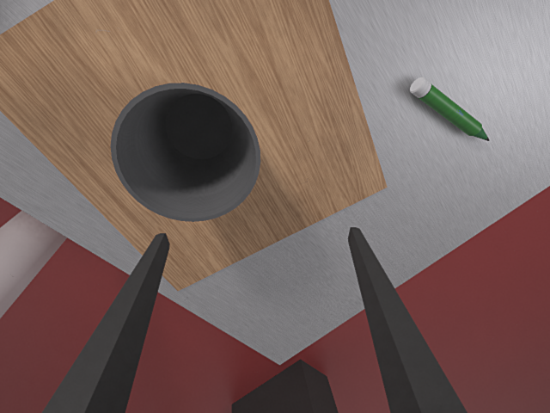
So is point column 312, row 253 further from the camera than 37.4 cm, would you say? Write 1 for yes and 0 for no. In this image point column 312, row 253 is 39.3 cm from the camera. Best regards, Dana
1
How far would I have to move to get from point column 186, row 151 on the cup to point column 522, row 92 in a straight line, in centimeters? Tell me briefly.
It comes to 38 cm.
